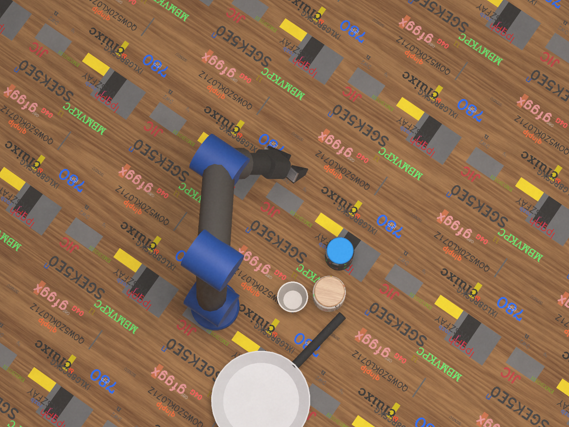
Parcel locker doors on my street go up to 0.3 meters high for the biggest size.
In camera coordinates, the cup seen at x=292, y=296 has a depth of 3.74 meters.
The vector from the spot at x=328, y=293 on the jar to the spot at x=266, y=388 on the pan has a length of 0.29 meters.
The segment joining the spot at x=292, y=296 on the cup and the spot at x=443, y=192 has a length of 0.46 meters.
